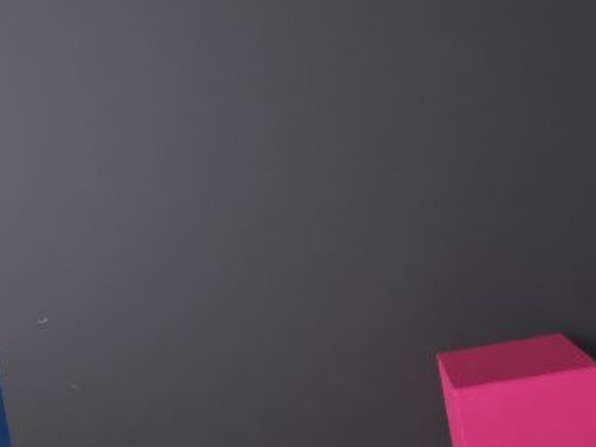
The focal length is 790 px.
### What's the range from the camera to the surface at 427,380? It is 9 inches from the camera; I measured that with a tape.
9 inches

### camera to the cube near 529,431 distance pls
8 inches

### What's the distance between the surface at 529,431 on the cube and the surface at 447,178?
3 inches

